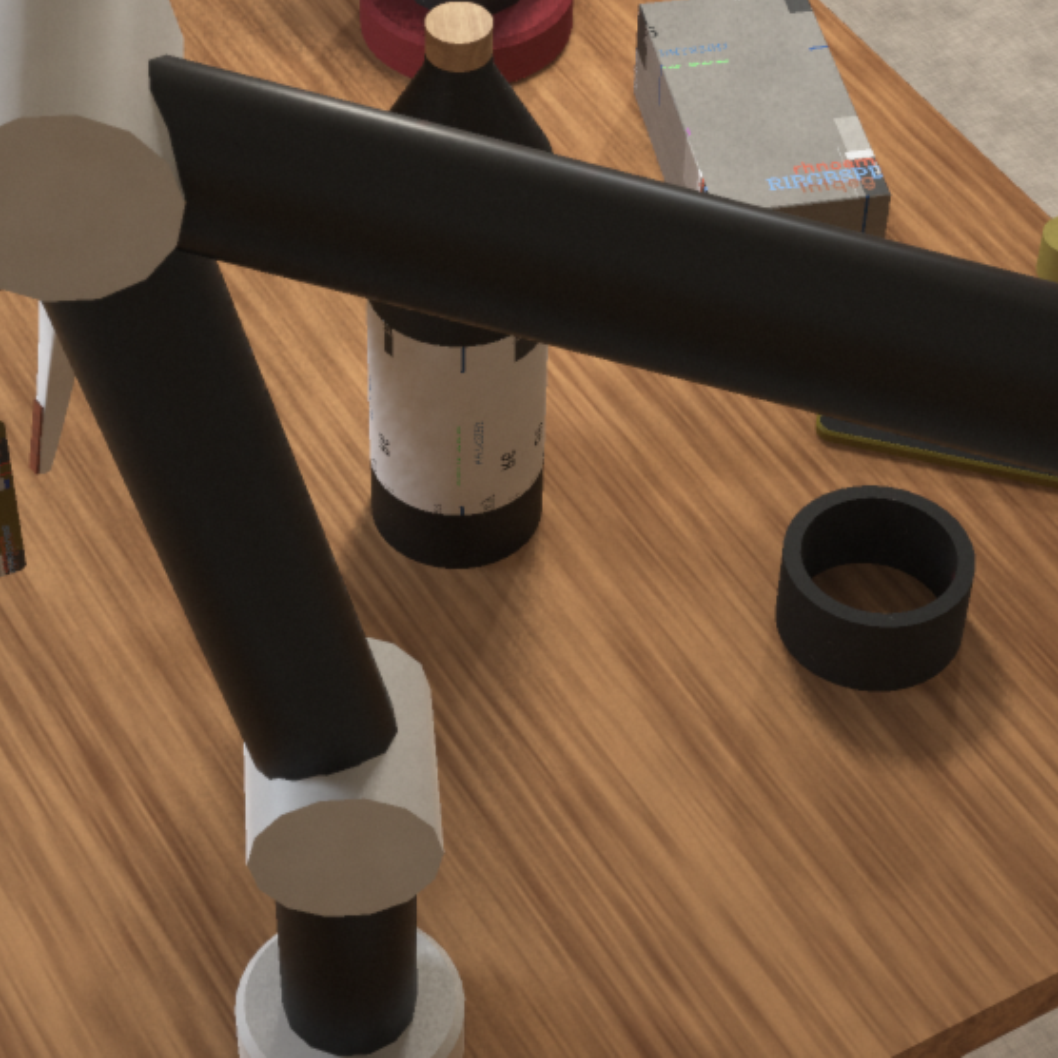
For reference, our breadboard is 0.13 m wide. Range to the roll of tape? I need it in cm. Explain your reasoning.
Actual size ≈ 8.9 cm
Endpoints: (782, 571), (967, 605)
Size in pixels = √((967 − 782)² + (605 − 571)²) = 188 px
Focal length ≈ 3030 px
Distance from the camera = focal length × actual size ÷ size in pixels = 3030 × 8.9 ÷ 188 = 143.4 cm
